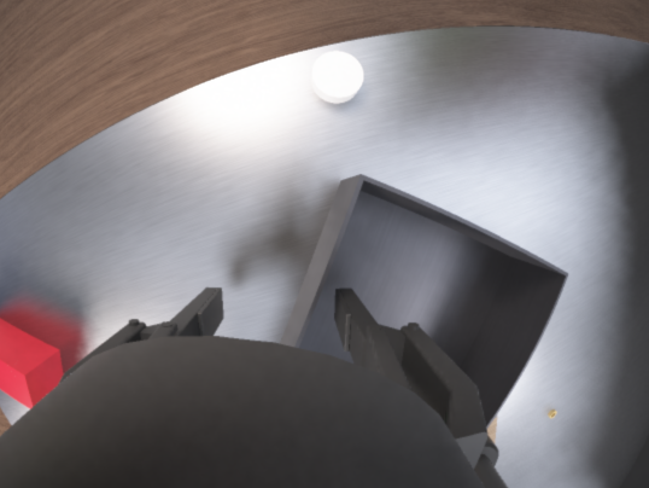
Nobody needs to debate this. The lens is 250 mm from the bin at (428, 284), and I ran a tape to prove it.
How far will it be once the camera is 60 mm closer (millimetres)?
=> 190 mm
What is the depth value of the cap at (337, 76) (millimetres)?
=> 207 mm
